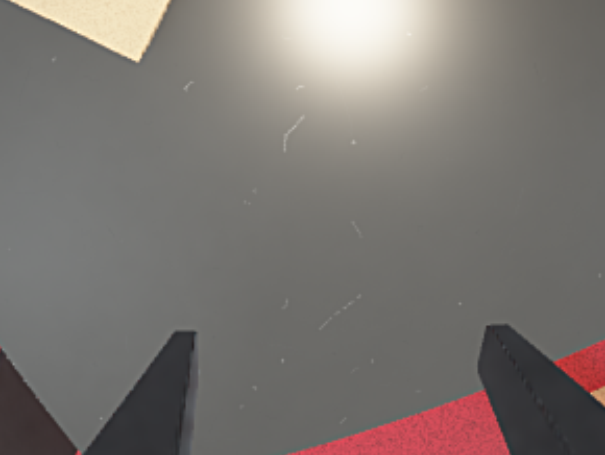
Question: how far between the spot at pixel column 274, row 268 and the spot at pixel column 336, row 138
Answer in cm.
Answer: 11.2

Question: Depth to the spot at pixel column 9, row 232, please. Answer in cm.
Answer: 46.1

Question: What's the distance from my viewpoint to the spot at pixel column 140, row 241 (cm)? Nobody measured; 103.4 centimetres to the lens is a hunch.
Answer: 47.2

